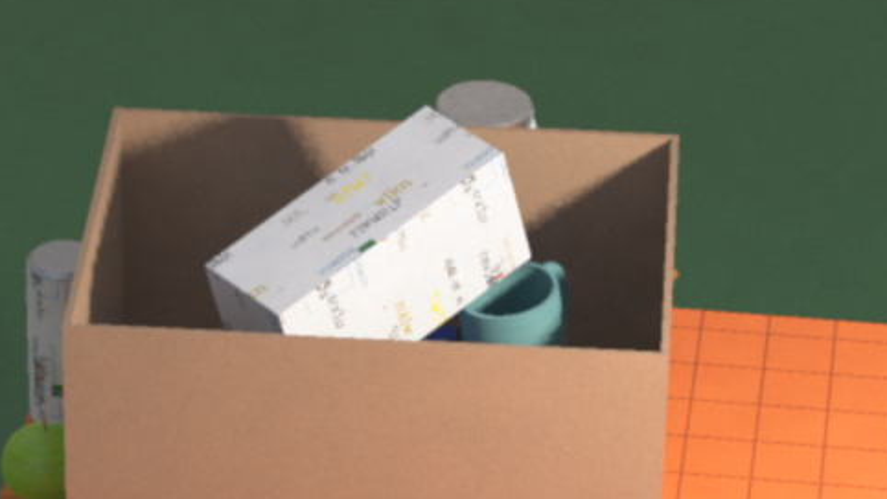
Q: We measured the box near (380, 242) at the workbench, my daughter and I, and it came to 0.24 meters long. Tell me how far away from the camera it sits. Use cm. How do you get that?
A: True size = 24.0 cm (given)
Opposite edges: (270, 332), (506, 162)
Apparent size = sqrt((506 - 270)^2 + (332 - 162)^2) = 291 px
Focal length: about 5140 px
Depth = focal length * true size / apparent size = 5140 * 24.0 / 291 = 423.9 cm
